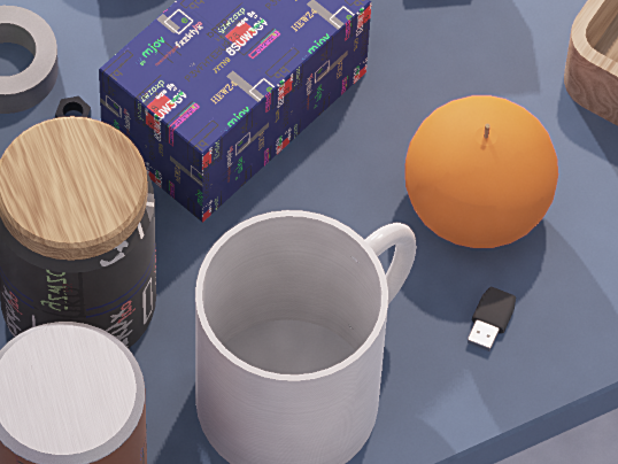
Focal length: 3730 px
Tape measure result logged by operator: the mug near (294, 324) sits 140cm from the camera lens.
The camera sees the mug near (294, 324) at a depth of 140cm.
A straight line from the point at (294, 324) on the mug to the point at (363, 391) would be 7cm long.
